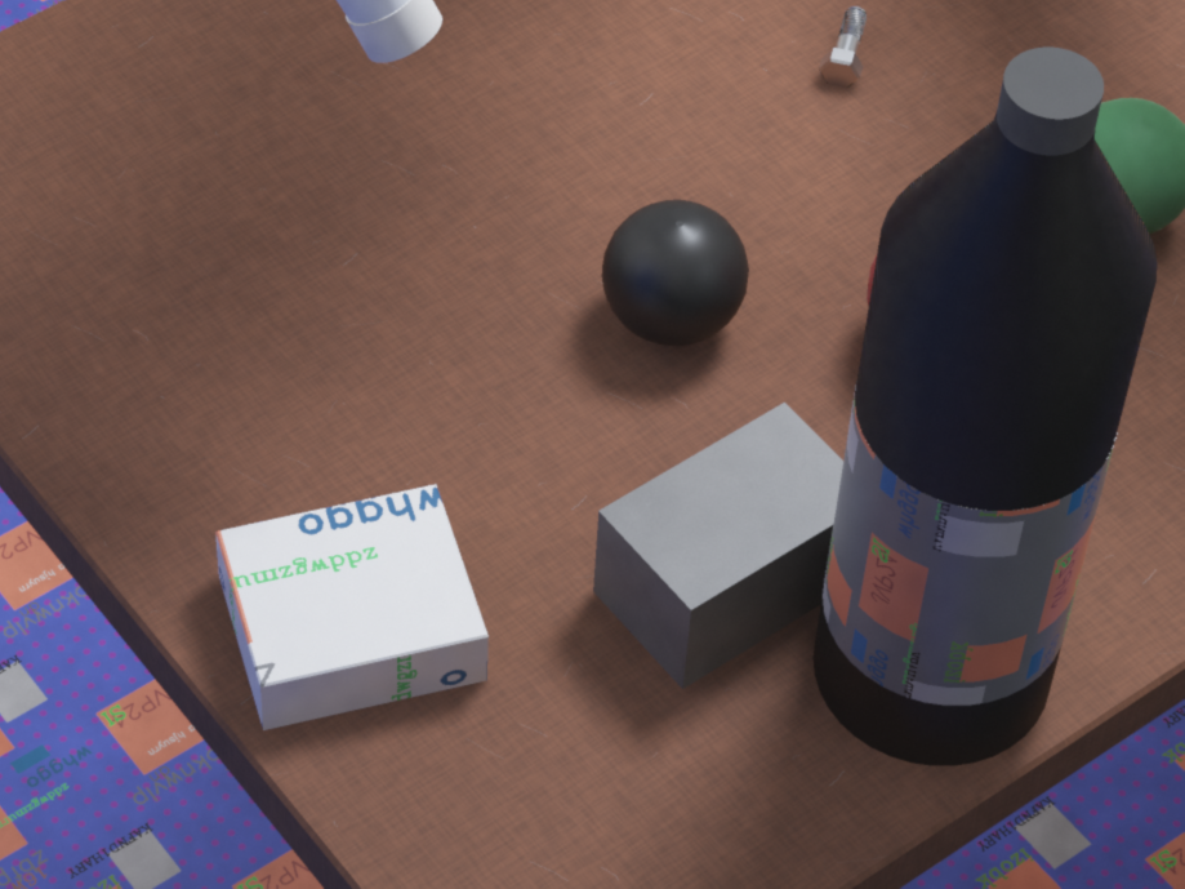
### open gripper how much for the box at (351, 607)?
around 8.8 centimeters

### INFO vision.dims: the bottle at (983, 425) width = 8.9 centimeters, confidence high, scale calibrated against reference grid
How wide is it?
8.9 centimeters

